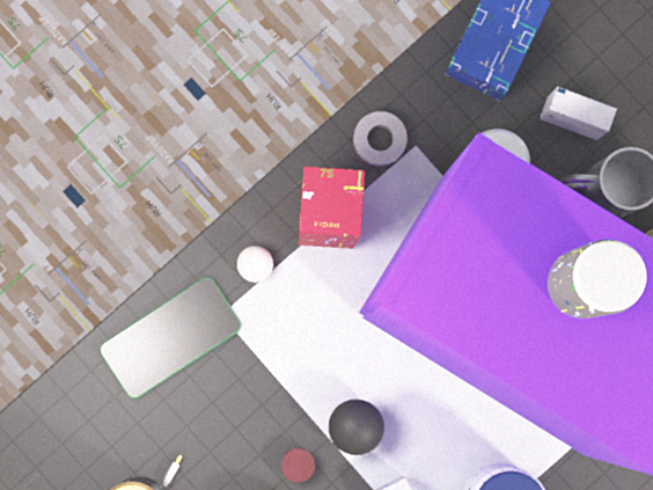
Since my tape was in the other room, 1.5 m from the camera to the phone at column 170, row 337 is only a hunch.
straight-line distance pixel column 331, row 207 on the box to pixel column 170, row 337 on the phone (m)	0.31
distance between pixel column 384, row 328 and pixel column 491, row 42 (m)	0.36
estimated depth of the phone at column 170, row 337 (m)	2.09
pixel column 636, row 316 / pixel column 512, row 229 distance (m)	0.15
